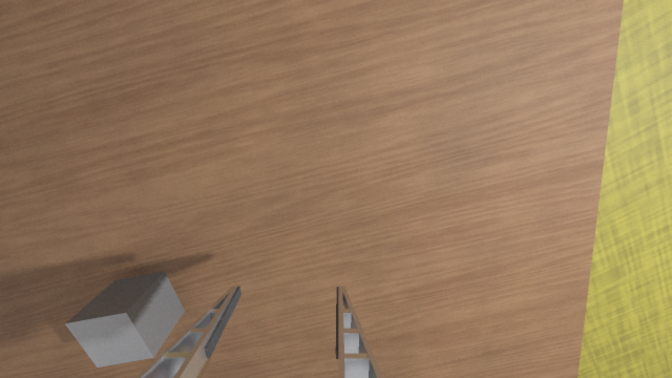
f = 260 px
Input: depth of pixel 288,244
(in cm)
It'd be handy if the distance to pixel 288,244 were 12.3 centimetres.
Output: The camera is 19 centimetres from pixel 288,244.
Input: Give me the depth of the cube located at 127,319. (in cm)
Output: Approximately 15.8 centimetres.
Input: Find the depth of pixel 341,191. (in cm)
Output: Its depth is about 17.7 centimetres.
